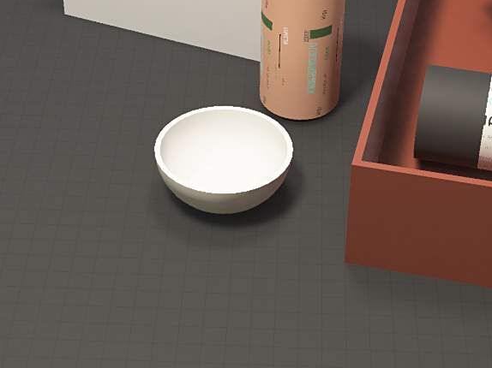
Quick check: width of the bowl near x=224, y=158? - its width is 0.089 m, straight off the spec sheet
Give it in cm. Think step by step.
Actual size = 8.9 cm (from the question)
So the width is 8.9 cm.
